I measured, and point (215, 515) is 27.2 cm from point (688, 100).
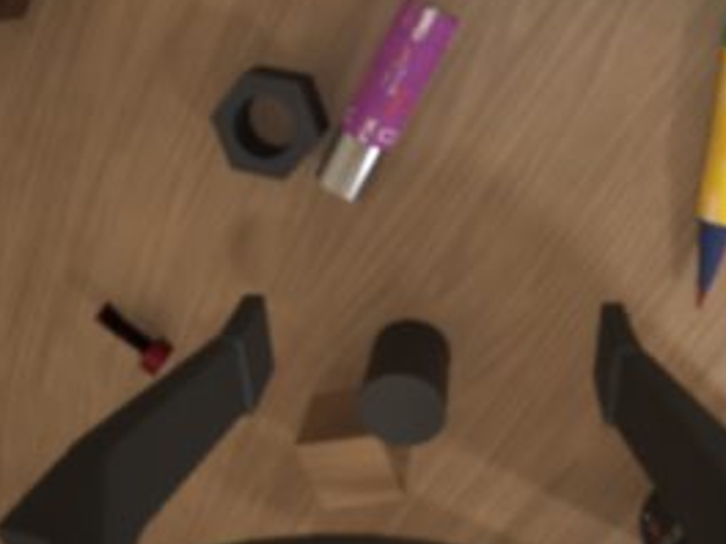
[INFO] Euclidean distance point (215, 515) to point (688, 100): 27.2 cm.
